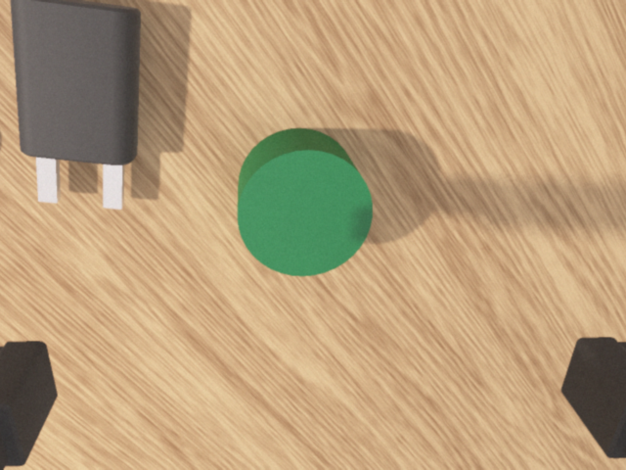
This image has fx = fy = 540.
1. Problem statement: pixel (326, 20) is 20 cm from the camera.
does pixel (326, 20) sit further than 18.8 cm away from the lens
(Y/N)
Y
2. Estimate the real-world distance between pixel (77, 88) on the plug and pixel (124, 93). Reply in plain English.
The segment joining pixel (77, 88) on the plug and pixel (124, 93) has a length of 1.6 cm.
